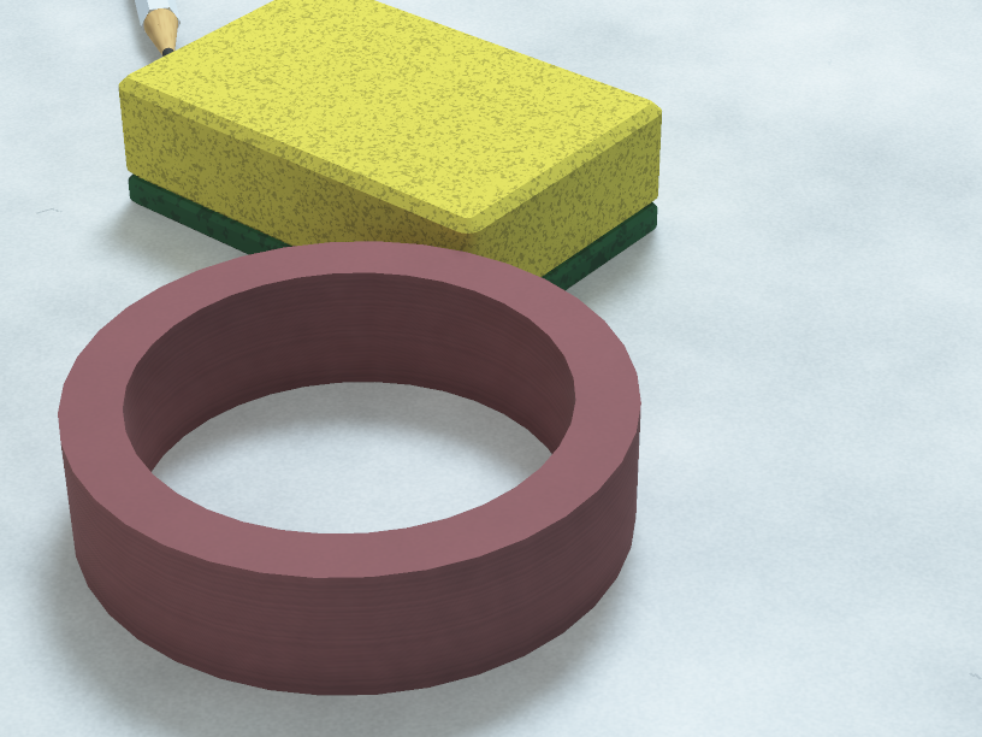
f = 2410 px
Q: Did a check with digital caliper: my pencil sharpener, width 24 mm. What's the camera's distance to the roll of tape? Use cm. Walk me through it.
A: Actual span ≈ 9.3 cm
Opposite edges: (66, 476), (638, 460)
Span in the image = √((638 - 66)² + (476 - 460)²) = 572 px
Distance = focal length · actual span / span in the image = 2410 · 9.3 / 572 = 39.2 cm
